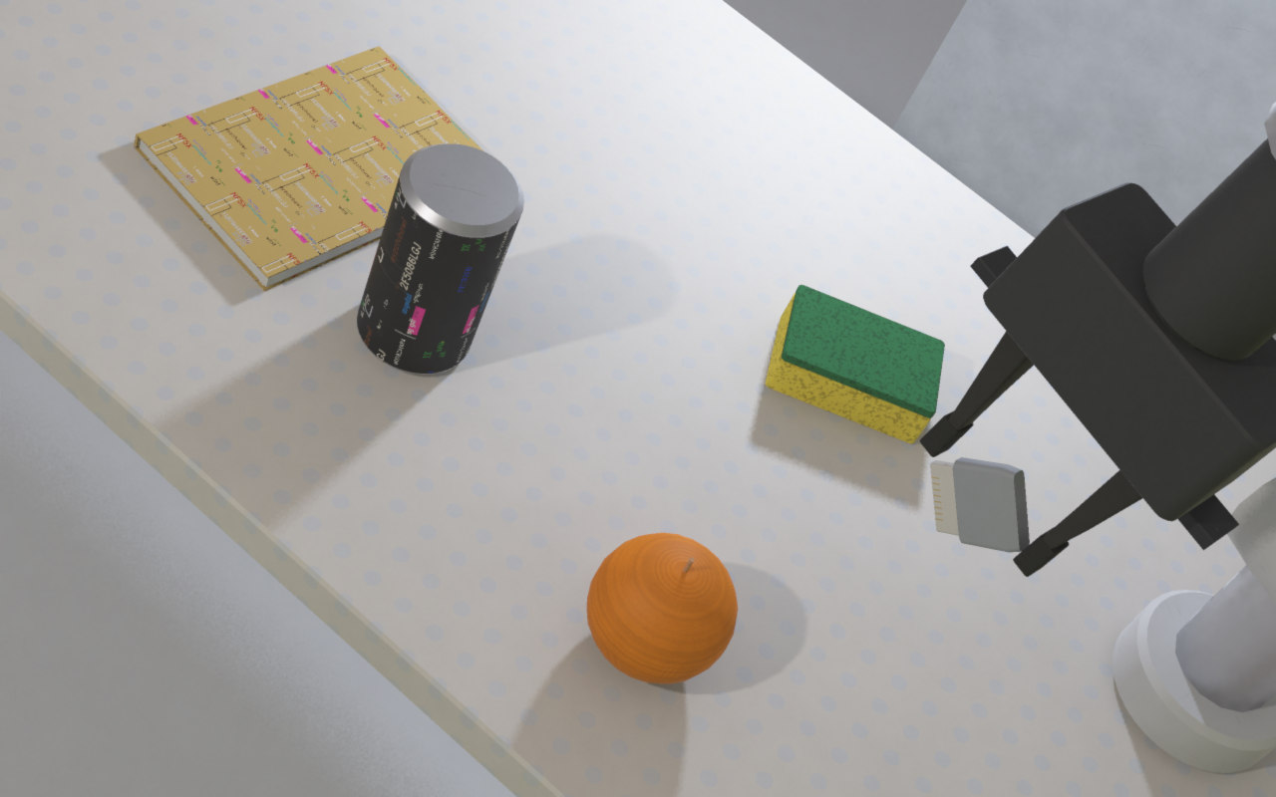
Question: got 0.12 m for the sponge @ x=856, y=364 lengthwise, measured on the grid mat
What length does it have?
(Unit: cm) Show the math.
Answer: Real size ≈ 12.0 cm, as given
So the length is 12.0 cm.
